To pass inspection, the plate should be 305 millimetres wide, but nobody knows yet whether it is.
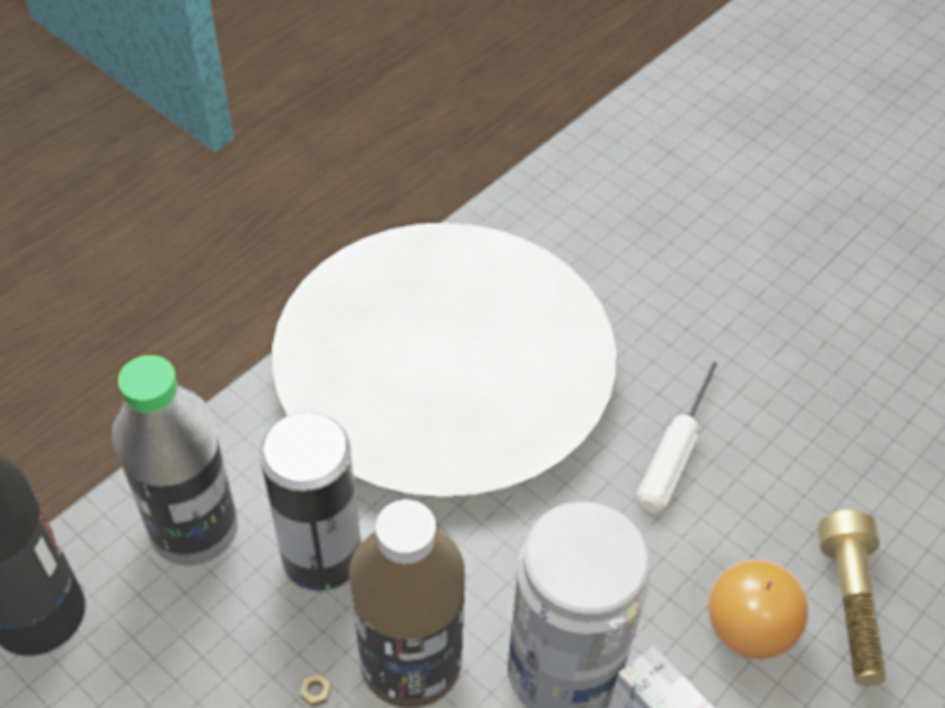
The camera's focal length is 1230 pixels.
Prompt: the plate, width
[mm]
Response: 245

